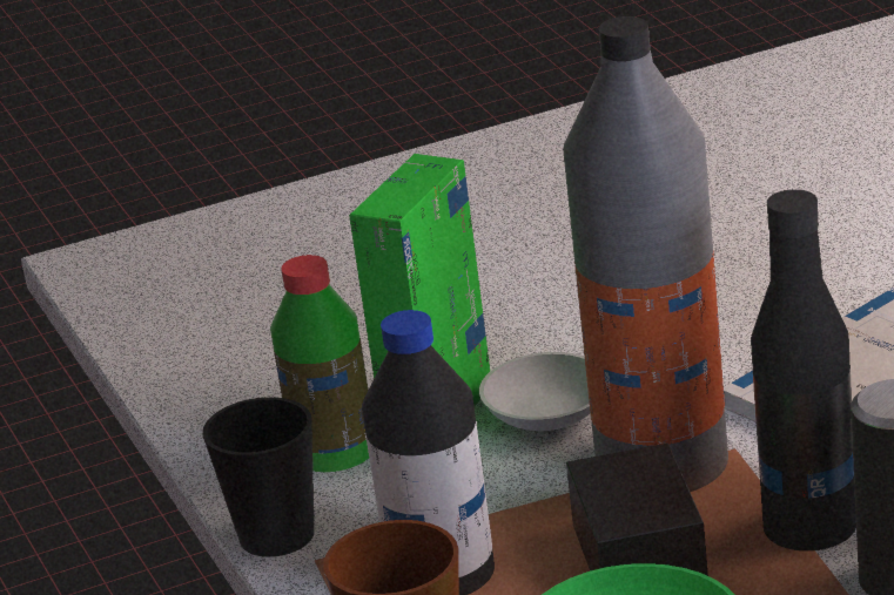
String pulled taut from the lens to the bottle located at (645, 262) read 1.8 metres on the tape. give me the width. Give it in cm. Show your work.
Distance from the camera ≈ 180.0 cm (given)
Edge pixels: (575, 260), (712, 249)
Span in the image = √((712 - 575)² + (260 - 249)²) = 137 px
Focal length ≈ 2880 px
Actual span = distance from the camera × span in the image / focal length = 180.0 × 137 / 2880 = 8.6 cm
